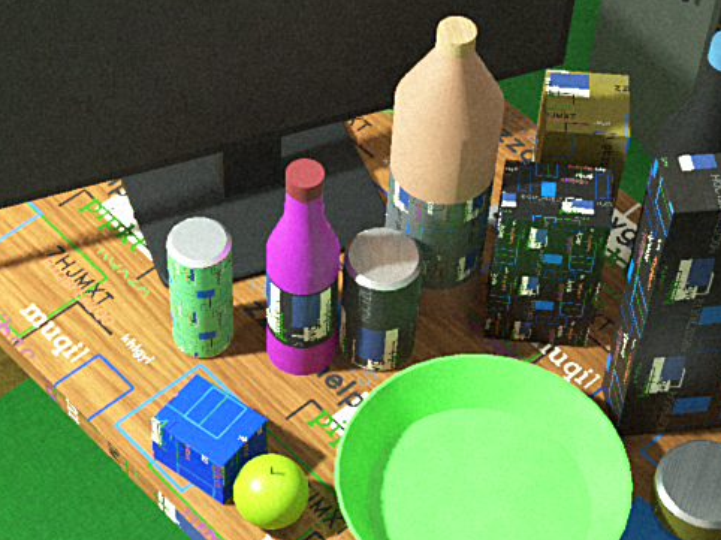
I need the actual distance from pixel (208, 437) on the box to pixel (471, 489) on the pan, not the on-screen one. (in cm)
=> 22 cm.
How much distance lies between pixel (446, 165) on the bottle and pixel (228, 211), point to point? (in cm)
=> 29 cm.
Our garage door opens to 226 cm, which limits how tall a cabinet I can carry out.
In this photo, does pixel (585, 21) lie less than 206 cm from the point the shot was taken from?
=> No.
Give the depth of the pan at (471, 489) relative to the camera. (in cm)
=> 160 cm.
